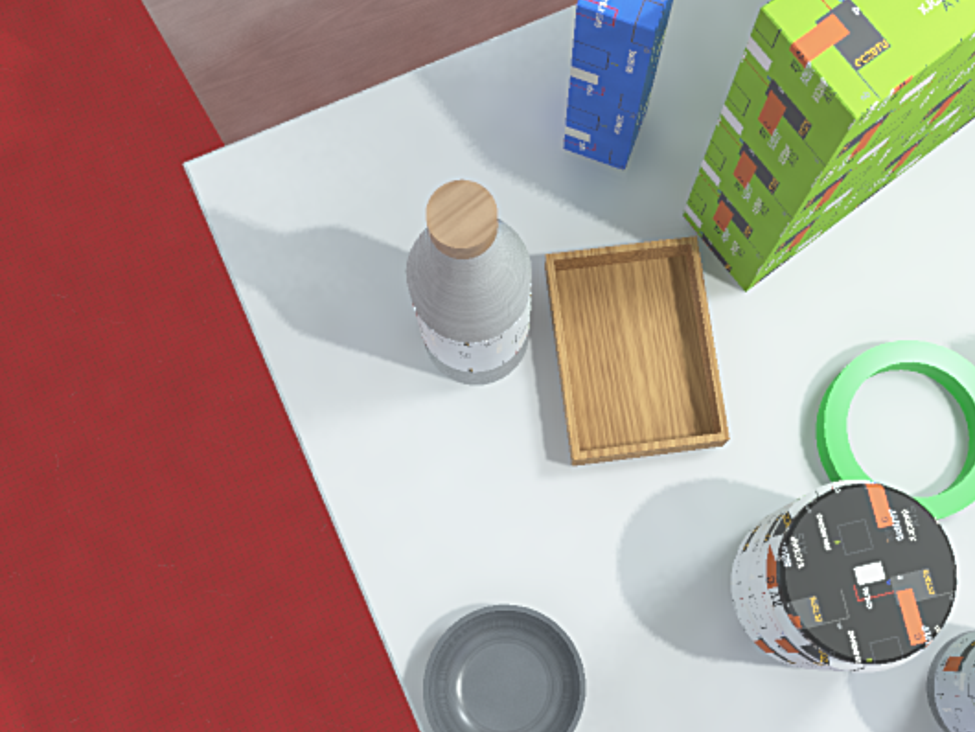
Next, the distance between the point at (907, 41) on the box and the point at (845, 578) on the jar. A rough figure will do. 25 centimetres
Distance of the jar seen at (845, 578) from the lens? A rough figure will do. 66 centimetres
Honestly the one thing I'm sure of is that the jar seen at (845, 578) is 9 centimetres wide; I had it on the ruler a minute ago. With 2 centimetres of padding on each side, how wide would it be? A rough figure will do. 13 centimetres
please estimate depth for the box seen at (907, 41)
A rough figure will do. 58 centimetres
